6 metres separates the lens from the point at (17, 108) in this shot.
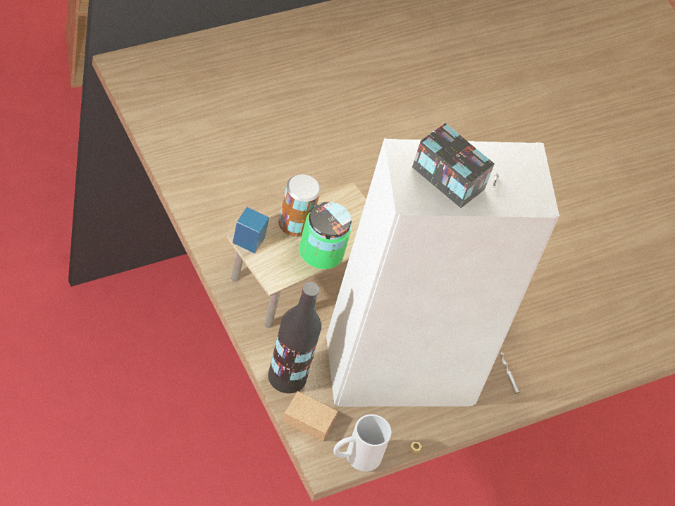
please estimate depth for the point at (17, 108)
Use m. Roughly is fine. 6
